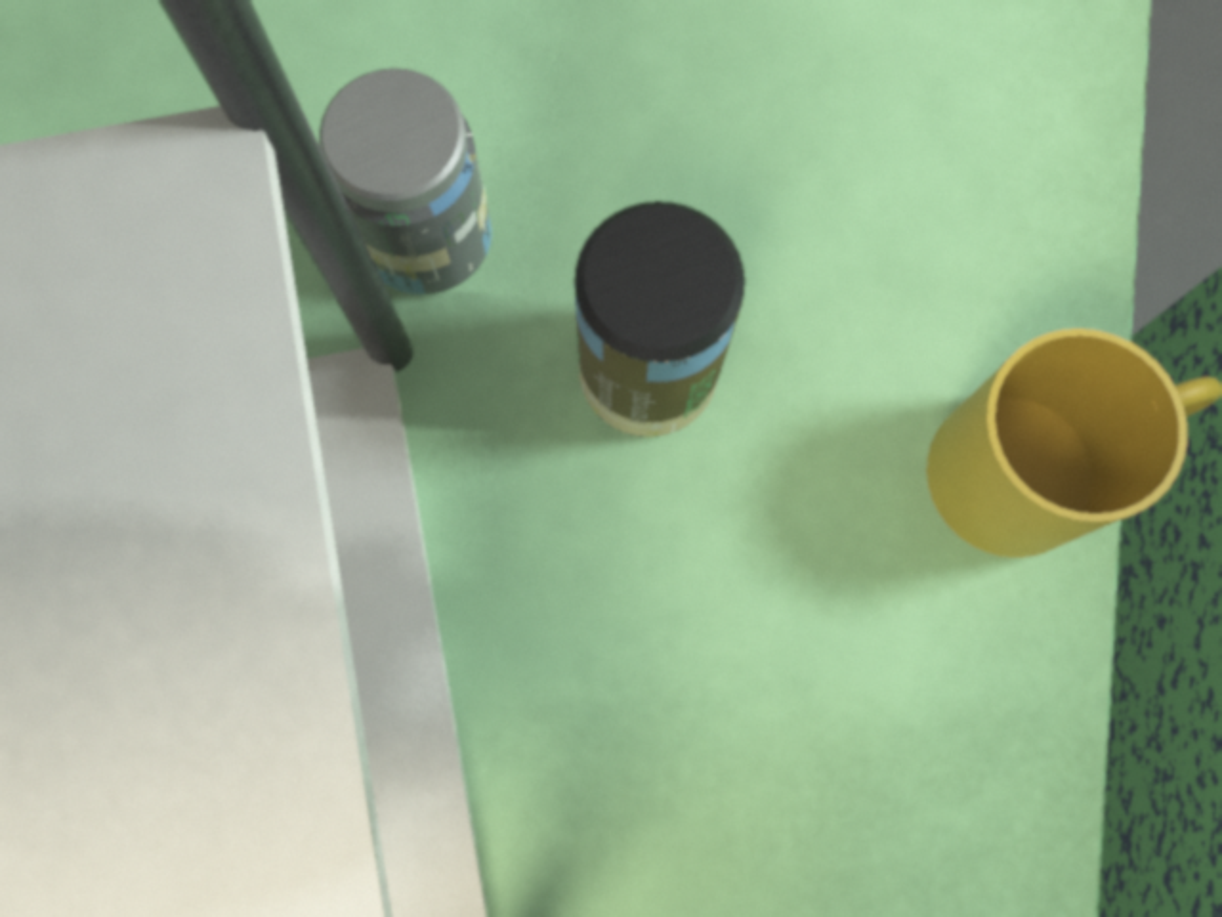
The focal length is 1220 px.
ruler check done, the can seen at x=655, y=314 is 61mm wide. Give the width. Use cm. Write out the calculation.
True span = 6.1 cm, as given
Answer: 6.1 cm
